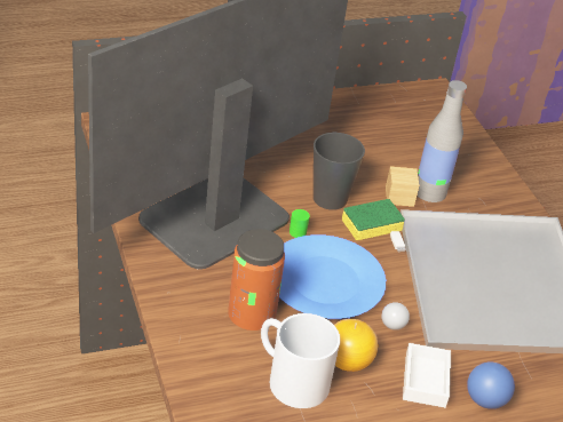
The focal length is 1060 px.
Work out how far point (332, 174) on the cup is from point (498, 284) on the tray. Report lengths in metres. about 0.33 m
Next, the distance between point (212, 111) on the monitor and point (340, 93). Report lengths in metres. about 0.56 m
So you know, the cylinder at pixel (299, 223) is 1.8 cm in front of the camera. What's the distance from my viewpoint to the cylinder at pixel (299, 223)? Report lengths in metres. 1.8 cm can't be right. It looks like about 1.77 m.
